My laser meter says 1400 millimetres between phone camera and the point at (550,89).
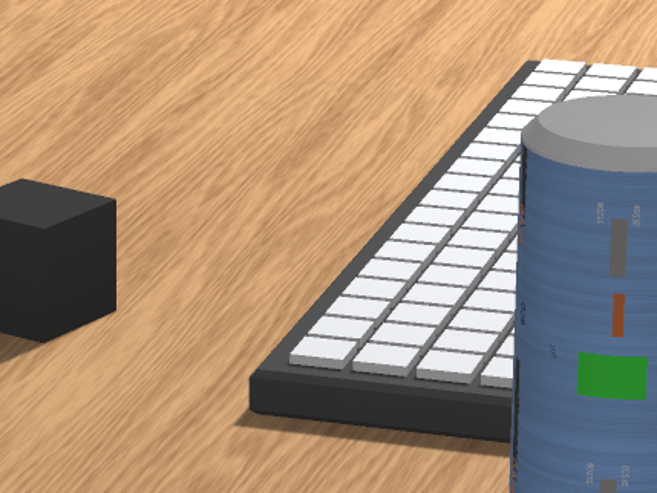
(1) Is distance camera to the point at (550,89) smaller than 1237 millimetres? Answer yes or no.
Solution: No.
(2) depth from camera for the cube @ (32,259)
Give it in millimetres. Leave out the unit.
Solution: 1172
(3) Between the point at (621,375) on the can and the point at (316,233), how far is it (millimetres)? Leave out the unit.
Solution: 370
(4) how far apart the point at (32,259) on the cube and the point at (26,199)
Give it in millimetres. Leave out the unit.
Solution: 29
